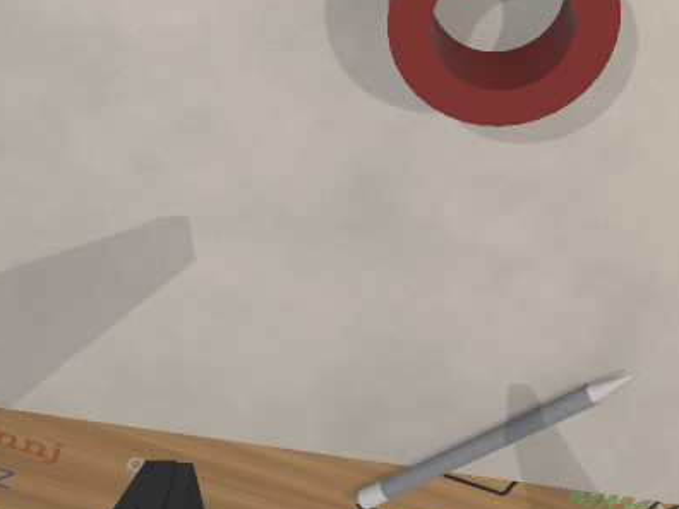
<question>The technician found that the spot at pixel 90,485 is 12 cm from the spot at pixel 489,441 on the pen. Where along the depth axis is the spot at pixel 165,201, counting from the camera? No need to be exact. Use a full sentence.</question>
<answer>The z-distance from the camera to the spot at pixel 165,201 is 21 cm.</answer>
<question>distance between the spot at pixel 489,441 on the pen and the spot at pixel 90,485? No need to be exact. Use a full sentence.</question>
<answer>A straight line from the spot at pixel 489,441 on the pen to the spot at pixel 90,485 would be 12 cm long.</answer>
